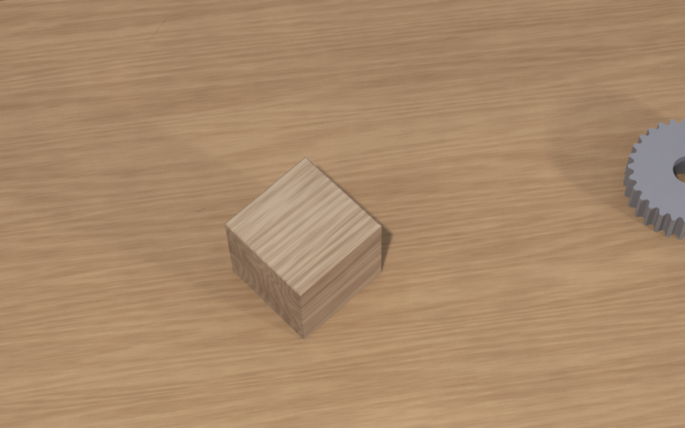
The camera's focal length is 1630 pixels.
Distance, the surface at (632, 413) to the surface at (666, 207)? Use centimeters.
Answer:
approx. 8.6 cm
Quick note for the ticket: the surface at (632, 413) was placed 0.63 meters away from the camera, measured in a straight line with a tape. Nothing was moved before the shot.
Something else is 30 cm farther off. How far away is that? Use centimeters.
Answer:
93 cm
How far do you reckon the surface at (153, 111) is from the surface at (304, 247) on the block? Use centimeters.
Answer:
approx. 11.8 cm
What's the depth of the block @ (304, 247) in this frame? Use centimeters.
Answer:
approx. 61.8 cm
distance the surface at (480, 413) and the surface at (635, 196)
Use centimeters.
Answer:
approx. 11.2 cm
